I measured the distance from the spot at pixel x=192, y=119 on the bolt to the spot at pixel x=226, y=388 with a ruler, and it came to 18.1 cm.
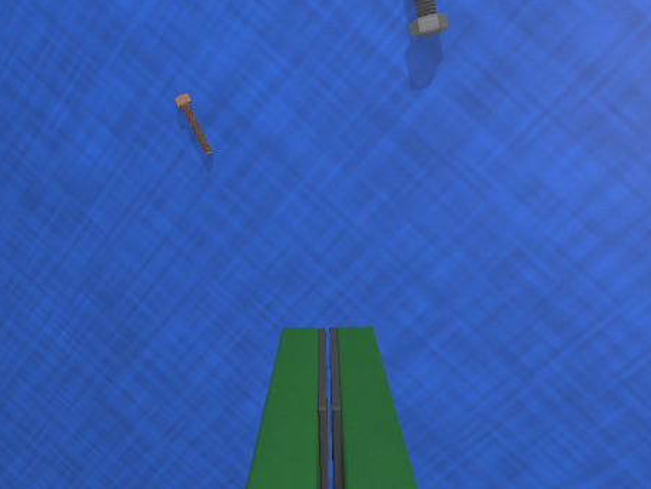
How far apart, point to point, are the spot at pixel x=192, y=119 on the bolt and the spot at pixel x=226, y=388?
18.1 cm
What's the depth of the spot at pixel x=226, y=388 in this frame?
35.2 cm
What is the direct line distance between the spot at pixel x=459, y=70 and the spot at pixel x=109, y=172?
22.3 cm
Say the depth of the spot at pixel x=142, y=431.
37.5 cm
